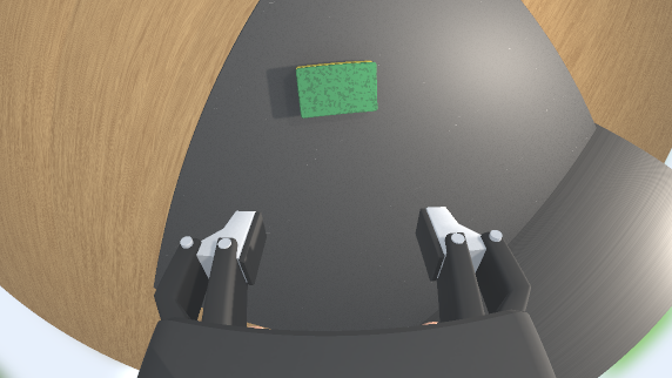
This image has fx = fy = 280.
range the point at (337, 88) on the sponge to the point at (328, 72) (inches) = 1
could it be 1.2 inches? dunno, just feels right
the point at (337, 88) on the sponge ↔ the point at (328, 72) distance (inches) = 1
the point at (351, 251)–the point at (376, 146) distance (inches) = 8.8
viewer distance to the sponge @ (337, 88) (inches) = 13.5
